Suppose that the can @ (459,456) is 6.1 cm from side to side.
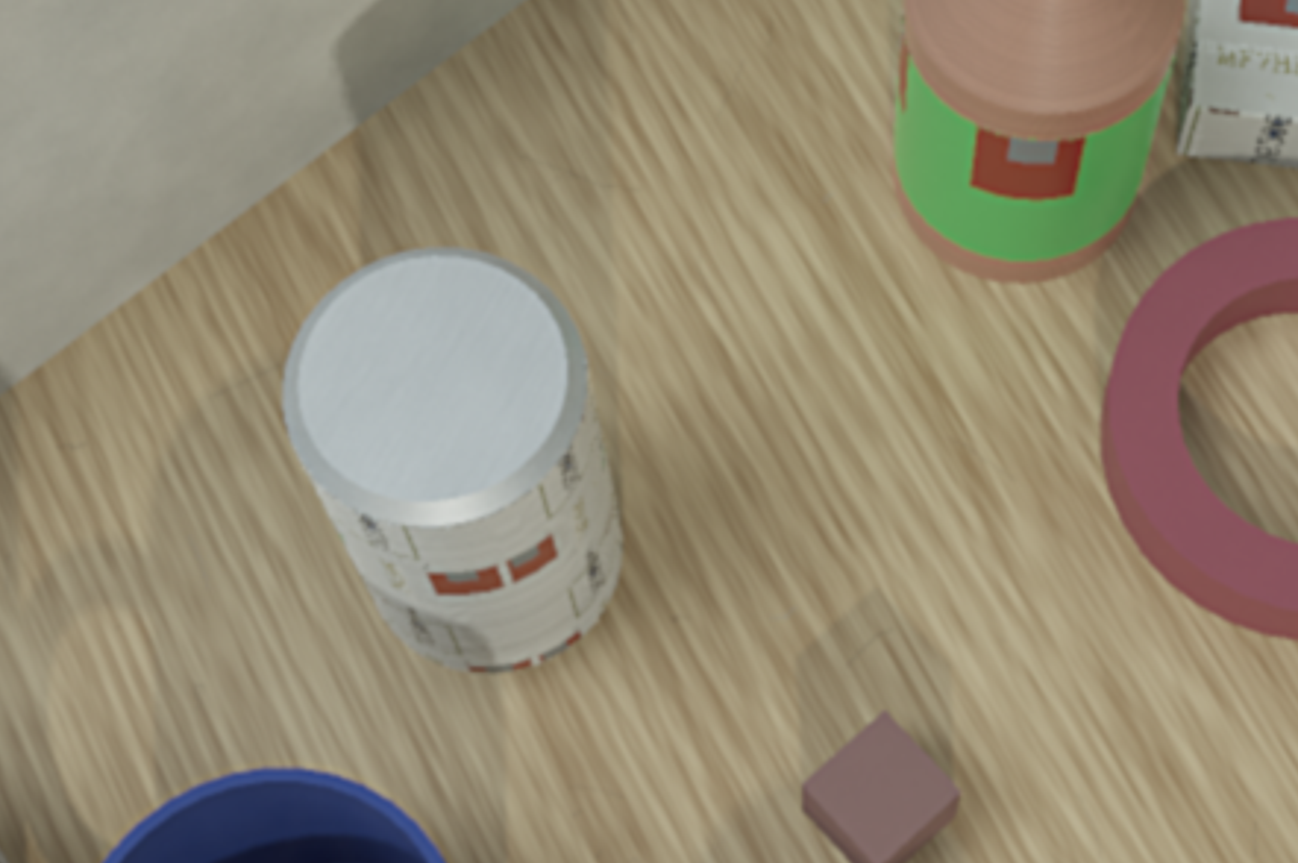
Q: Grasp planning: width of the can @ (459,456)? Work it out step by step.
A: Real size ≈ 6.1 cm (your figure)
So the width is 6.1 cm.
